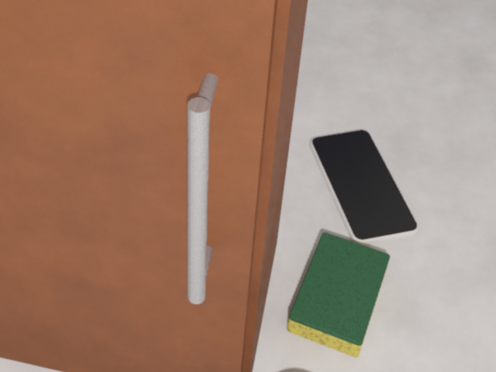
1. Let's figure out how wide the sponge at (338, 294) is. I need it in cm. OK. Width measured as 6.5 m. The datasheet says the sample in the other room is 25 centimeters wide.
Roughly 6.5 centimeters. The 6.5 m figure must have the wrong number or unit.
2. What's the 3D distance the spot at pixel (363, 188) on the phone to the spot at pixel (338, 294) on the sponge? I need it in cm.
around 14.7 centimeters
